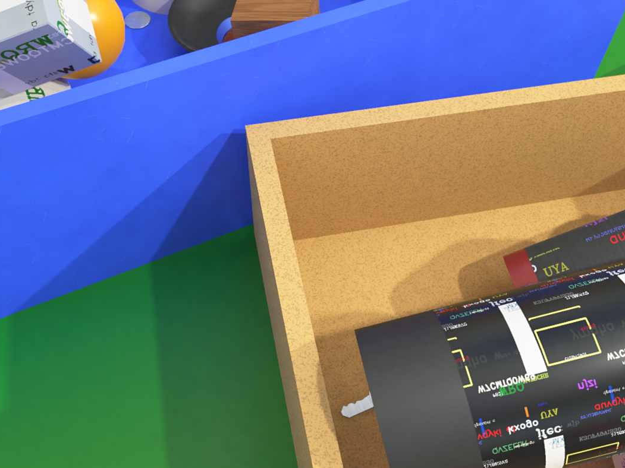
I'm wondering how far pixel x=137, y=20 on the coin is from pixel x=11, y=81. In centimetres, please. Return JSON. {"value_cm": 23}
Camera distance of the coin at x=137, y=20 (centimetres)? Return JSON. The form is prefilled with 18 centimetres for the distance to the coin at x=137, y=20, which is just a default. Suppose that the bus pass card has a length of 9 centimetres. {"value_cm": 67}
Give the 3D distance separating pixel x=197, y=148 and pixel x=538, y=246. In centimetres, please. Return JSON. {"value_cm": 23}
